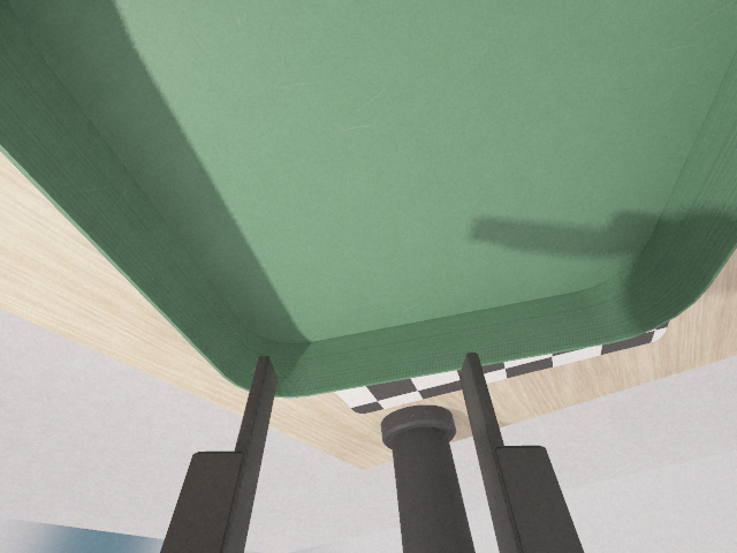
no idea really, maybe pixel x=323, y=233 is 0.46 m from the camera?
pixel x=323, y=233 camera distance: 0.211 m
